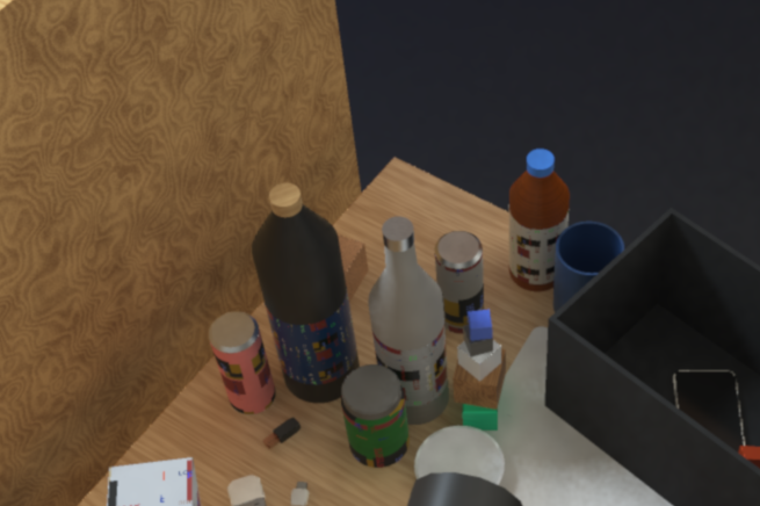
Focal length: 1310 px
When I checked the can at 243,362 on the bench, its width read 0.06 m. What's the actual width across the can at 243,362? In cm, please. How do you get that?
Actual size = 6.0 cm (given)
So the width is 6.0 cm.
